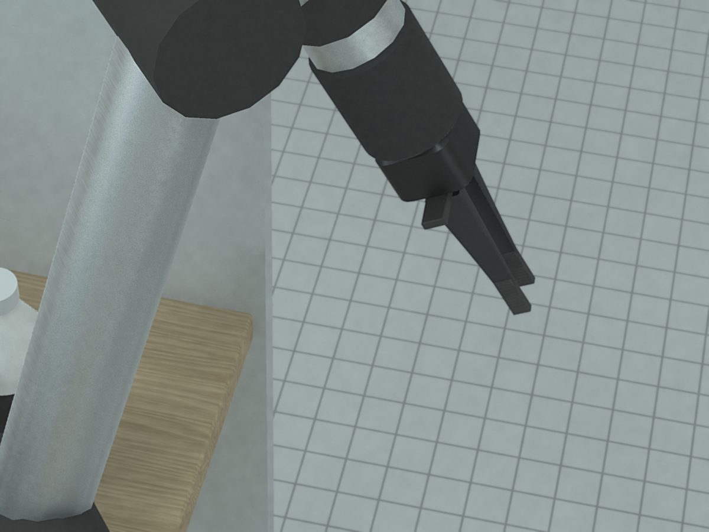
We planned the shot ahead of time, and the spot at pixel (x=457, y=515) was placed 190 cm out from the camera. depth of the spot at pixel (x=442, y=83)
In camera coordinates, the spot at pixel (x=442, y=83) has a depth of 93 cm.
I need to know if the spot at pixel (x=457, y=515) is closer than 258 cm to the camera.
yes
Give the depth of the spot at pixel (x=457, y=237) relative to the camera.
The distance between the lens and the spot at pixel (x=457, y=237) is 99 cm.
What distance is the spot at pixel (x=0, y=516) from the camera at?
Measured from the camera, the spot at pixel (x=0, y=516) is 93 cm away.
